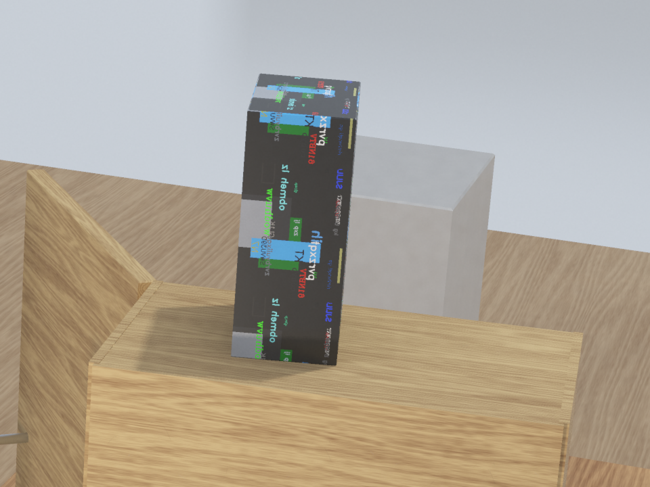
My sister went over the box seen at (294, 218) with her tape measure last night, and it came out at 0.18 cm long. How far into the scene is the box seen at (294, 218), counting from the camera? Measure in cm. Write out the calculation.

0.18 cm can't be right, so I'll go by the picture.
True size ≈ 17.9 cm
Opposite edges: (282, 360), (305, 77)
Apparent size = √((305 - 282)² + (360 - 77)²) = 284 px
Focal length ≈ 2180 px
Distance = focal length · true size / apparent size = 2180 · 17.9 / 284 = 137.4 cm
